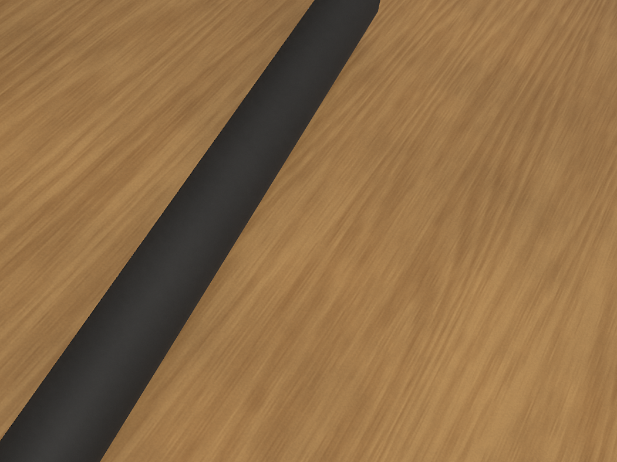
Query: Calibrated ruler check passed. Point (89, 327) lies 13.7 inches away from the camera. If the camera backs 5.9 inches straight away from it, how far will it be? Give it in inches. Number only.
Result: 19.6
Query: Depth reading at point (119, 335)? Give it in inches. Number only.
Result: 13.6
